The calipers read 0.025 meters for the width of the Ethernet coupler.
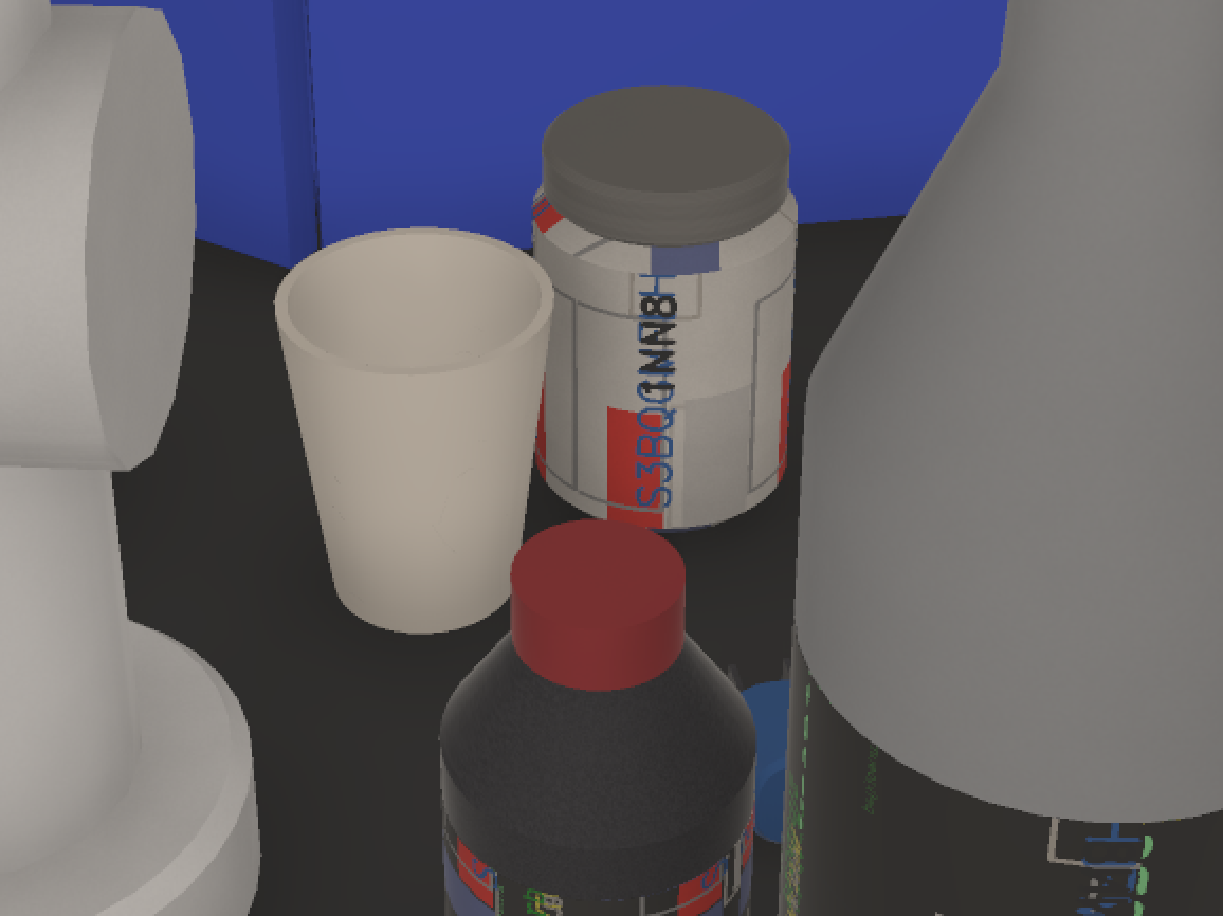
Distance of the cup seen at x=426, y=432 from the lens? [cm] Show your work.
Actual size ≈ 5.6 cm
Opposite edges: (296, 413), (533, 444)
Size in pixels = sqrt((533 - 296)^2 + (444 - 413)^2) = 239 px
Focal length ≈ 2310 px
Depth = focal length * actual size / size in pixels = 2310 * 5.6 / 239 = 54.1 cm
